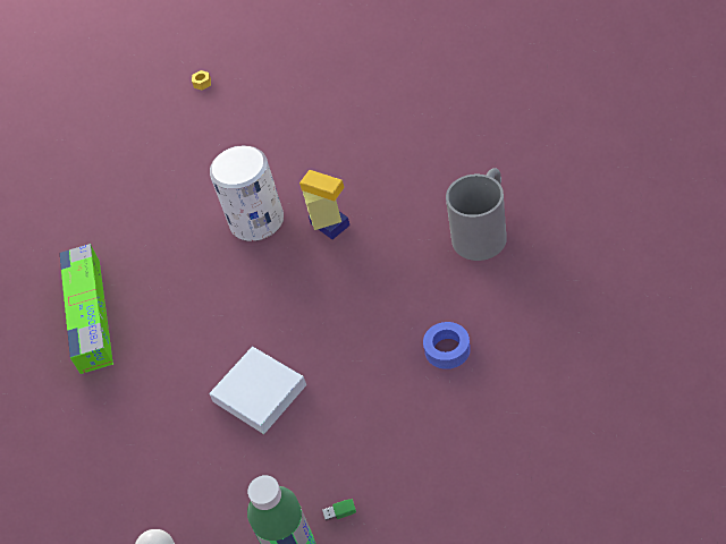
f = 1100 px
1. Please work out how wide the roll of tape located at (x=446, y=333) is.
5.2 centimeters
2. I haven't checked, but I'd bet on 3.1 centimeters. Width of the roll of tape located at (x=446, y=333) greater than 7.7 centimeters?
no
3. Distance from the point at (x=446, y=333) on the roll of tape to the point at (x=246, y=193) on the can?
30.6 centimeters
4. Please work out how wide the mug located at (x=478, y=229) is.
6.5 centimeters
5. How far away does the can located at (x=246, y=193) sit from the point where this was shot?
136.3 centimeters
